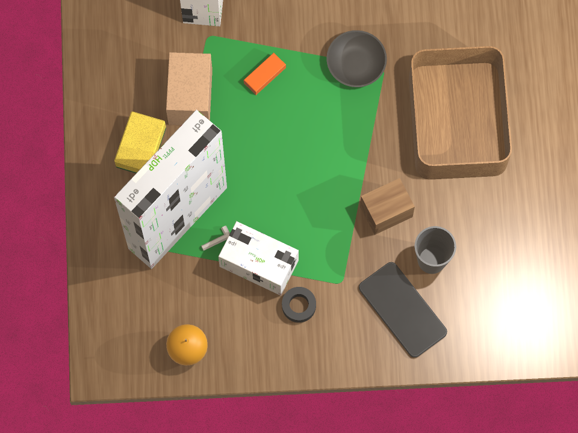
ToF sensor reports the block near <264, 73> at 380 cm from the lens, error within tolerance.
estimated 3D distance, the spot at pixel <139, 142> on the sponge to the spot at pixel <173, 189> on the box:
31 cm.
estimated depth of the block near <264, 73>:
380 cm.
